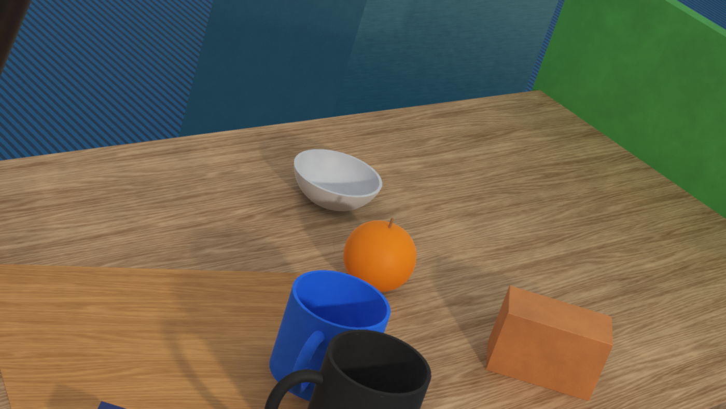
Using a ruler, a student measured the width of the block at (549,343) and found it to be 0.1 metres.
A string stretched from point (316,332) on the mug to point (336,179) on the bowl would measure 0.37 metres.
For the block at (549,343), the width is 0.1 metres.
